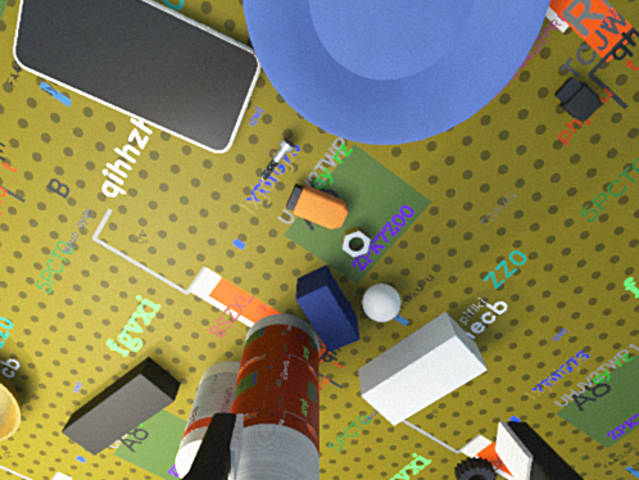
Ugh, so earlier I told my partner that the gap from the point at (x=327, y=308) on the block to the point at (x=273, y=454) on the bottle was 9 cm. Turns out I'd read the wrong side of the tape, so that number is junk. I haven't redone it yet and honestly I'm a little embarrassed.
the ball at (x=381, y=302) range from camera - 37 cm
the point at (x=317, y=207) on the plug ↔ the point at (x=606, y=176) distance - 21 cm
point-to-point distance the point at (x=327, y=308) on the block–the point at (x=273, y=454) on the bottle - 12 cm
